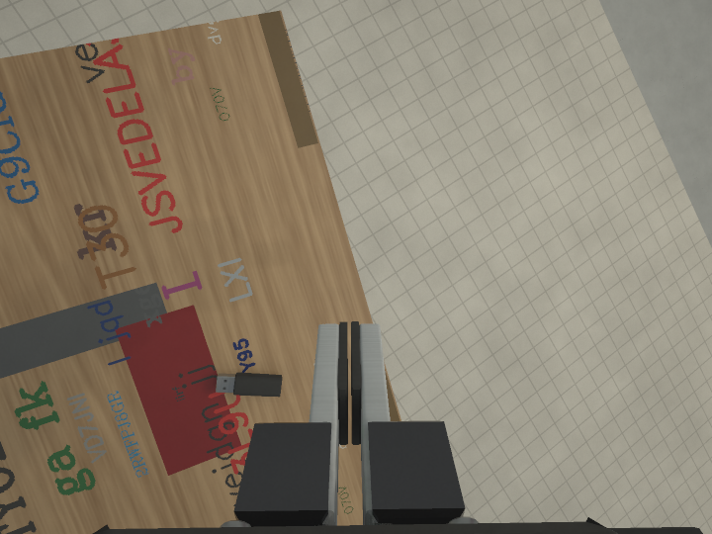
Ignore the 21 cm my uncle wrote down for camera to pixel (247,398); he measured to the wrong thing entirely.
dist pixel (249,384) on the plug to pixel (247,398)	1.7 cm
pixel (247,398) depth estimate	26.4 cm
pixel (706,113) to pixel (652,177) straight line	145.4 cm
